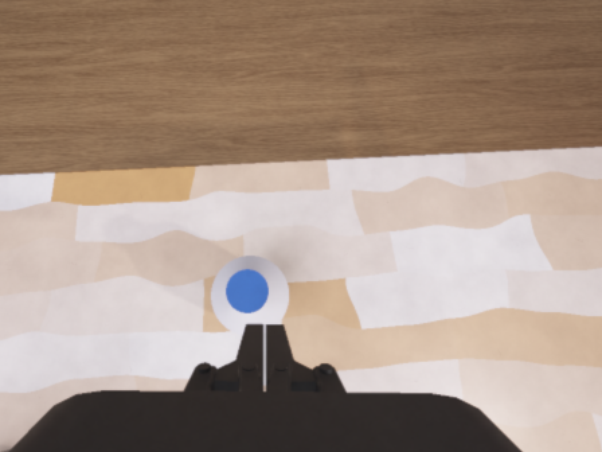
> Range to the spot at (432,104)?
127.5 cm
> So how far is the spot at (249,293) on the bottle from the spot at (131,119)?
117 cm
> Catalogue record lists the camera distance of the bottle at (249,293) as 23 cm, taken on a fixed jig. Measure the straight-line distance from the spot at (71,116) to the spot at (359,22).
118.7 cm
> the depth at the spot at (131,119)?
114.6 cm
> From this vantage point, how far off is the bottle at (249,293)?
23 cm
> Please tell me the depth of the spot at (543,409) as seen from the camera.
37.7 cm
